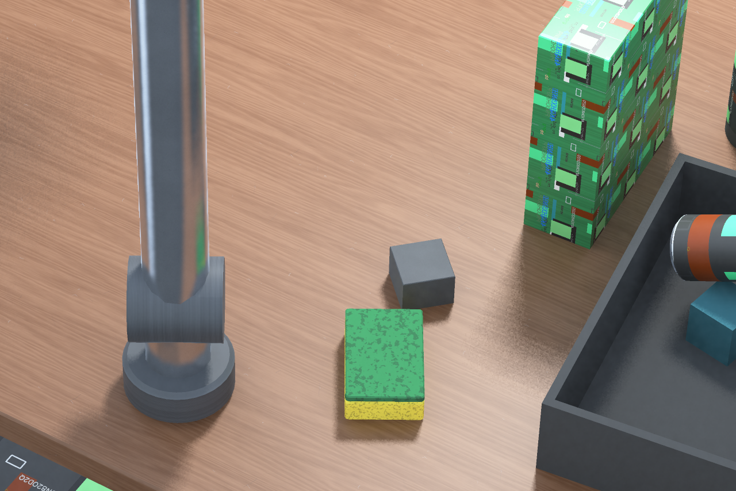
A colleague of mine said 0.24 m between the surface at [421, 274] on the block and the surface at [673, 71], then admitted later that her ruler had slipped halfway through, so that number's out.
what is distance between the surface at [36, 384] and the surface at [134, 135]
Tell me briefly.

Somewhere around 0.29 m.

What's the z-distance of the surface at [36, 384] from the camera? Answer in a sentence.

That's 2.41 m.

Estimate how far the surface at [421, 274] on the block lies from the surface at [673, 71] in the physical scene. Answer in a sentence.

They're about 0.29 m apart.

